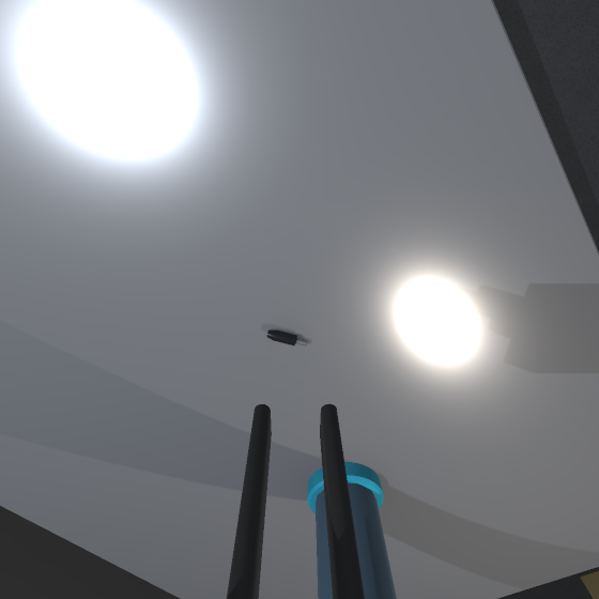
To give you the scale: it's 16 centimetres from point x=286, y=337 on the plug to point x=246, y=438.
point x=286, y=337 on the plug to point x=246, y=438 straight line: 16 centimetres.
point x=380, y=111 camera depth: 25.4 centimetres.
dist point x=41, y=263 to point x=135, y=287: 8.4 centimetres.
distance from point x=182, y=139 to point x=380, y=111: 15.1 centimetres.
